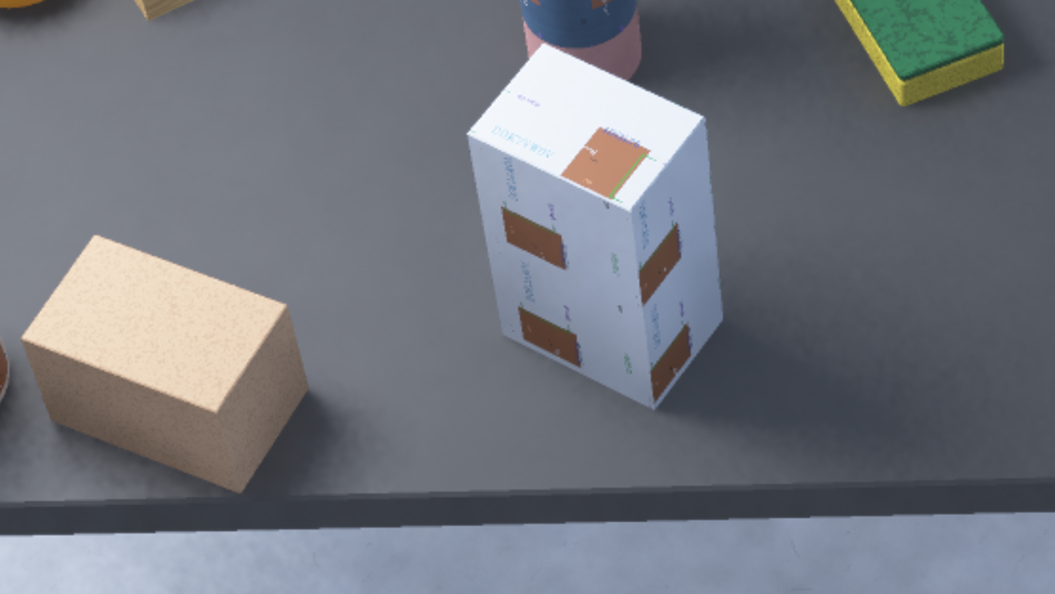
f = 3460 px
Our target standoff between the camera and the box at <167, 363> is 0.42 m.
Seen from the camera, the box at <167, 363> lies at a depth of 1.64 m.
